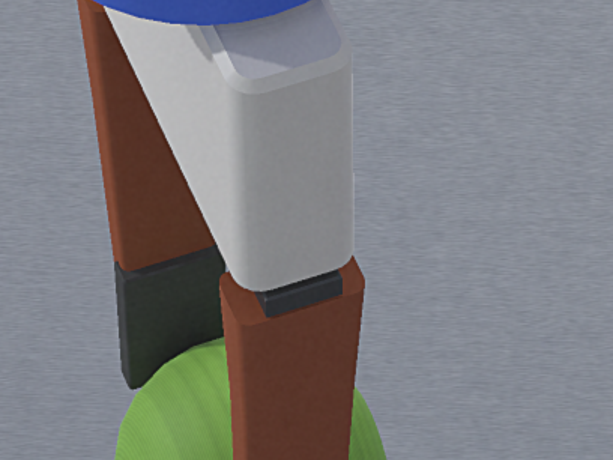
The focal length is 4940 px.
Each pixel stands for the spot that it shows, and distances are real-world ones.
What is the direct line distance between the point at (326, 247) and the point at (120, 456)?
Close to 14.2 centimetres.
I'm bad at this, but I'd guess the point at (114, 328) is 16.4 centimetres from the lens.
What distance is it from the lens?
Depth: 243.5 centimetres.
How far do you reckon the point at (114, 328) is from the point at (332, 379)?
I'd say 146.5 centimetres.
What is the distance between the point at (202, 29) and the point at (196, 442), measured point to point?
Close to 16.4 centimetres.
